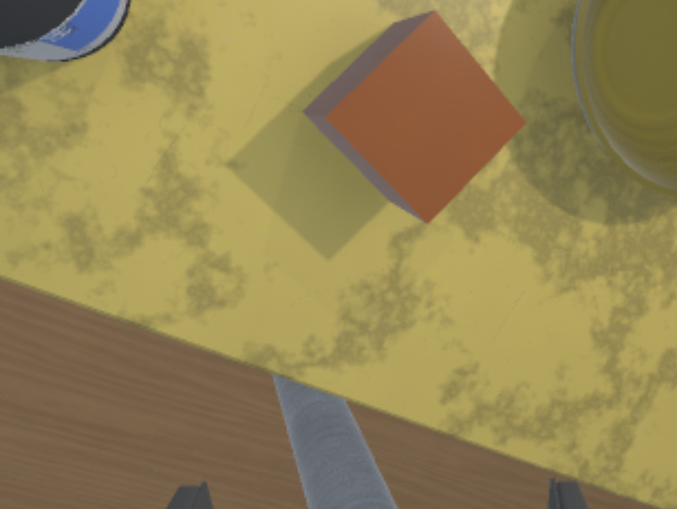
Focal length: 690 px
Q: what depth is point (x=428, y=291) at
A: 31.1 centimetres.
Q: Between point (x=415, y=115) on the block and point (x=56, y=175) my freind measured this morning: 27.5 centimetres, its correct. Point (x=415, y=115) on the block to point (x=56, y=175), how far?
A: 27.5 centimetres.
